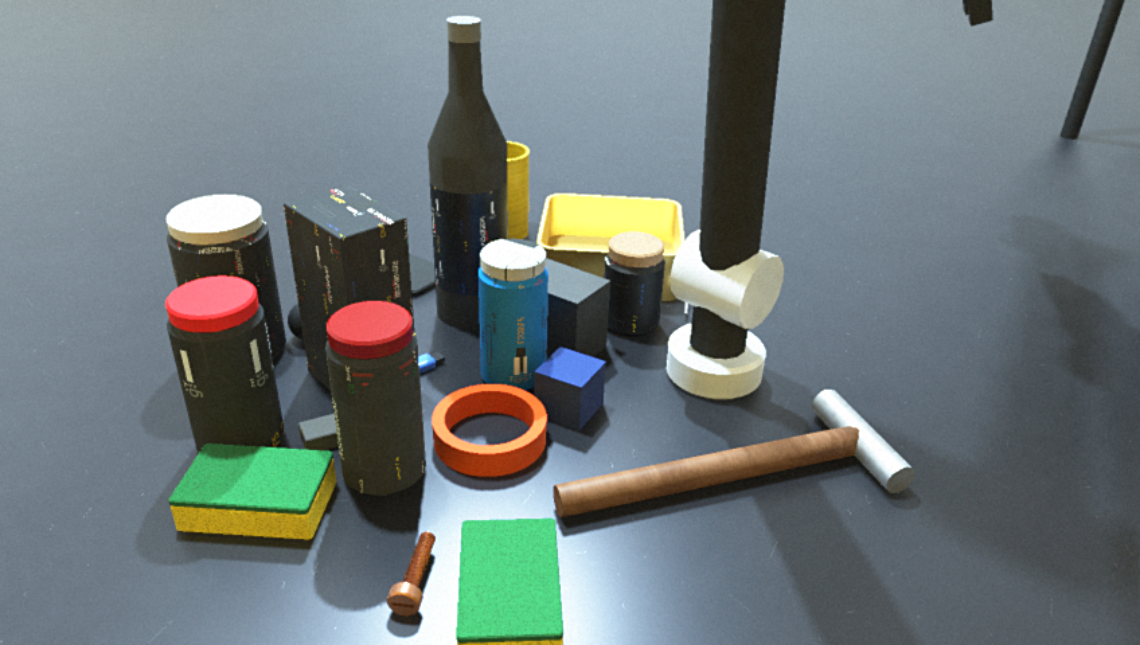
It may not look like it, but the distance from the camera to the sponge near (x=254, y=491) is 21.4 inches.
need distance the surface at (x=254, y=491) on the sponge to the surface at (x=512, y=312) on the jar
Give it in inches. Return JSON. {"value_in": 8.5}
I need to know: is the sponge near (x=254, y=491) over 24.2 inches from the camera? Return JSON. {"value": false}
